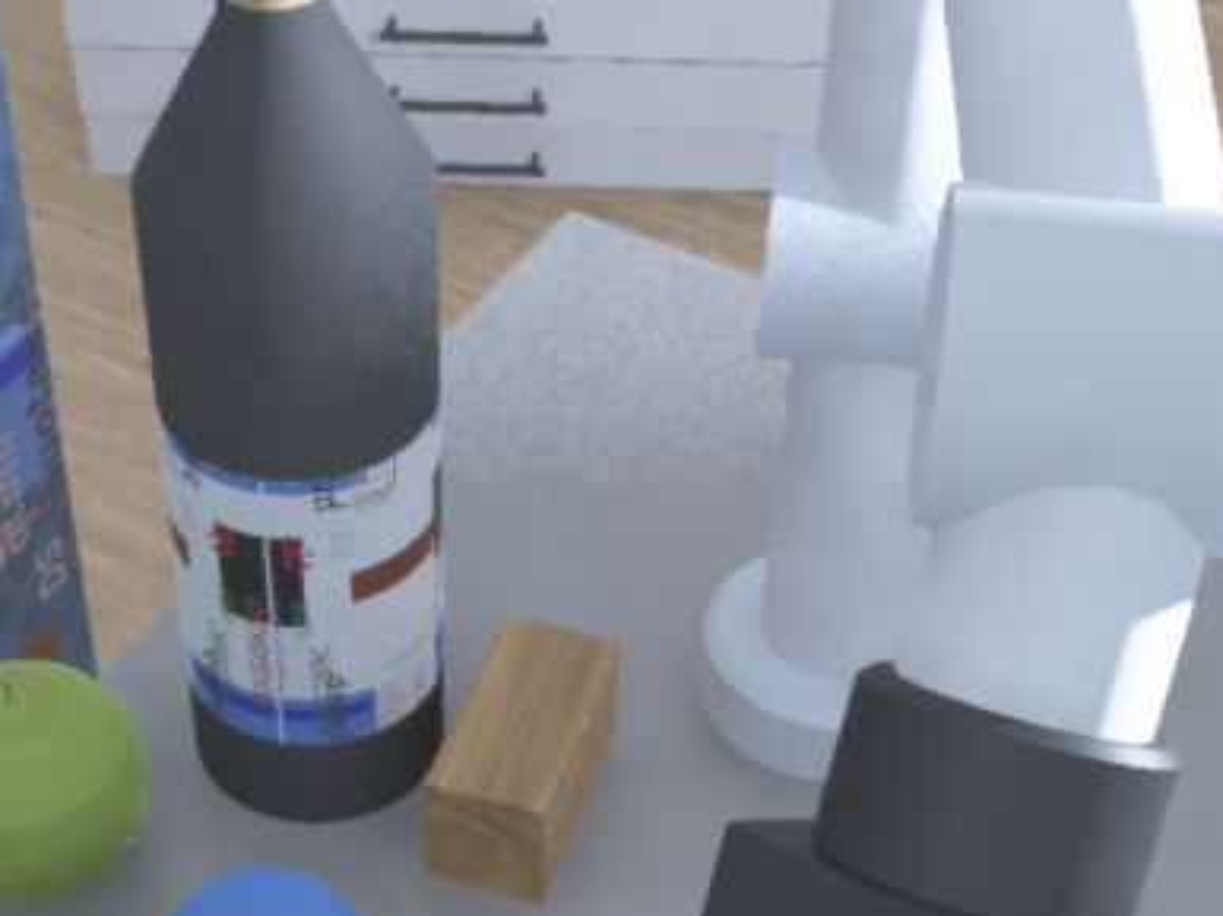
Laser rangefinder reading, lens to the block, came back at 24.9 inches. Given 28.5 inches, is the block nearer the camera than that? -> yes
